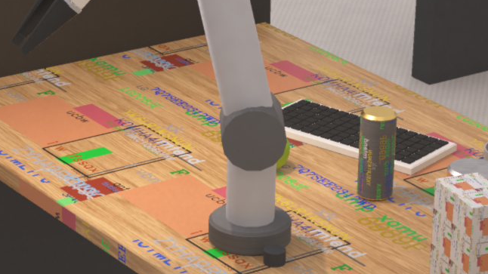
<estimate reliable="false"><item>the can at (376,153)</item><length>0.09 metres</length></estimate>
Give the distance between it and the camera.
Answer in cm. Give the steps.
Physical span ≈ 14.2 cm
Edge pixels: (374, 201), (379, 106)
Span in pixels = sqrt((379 - 374)^2 + (201 - 106)^2) = 95 px
Focal length ≈ 2050 px
Depth = focal length * physical span / span in pixels = 2050 * 14.2 / 95 = 306.4 cm
